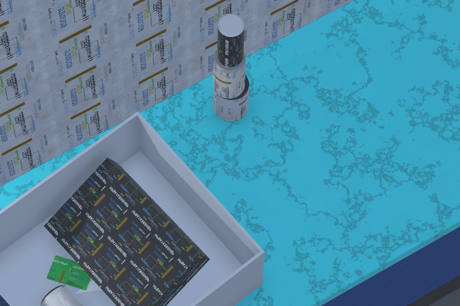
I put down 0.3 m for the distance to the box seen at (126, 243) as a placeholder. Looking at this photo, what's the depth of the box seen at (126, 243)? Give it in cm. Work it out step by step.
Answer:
Real size ≈ 19.9 cm
Edge pixels: (90, 277), (161, 208)
Size in pixels = √((161 - 90)² + (277 - 208)²) = 99 px
Focal length ≈ 1820 px
Distance from the camera = focal length · real size / size in pixels = 1820 · 19.9 / 99 = 365.8 cm
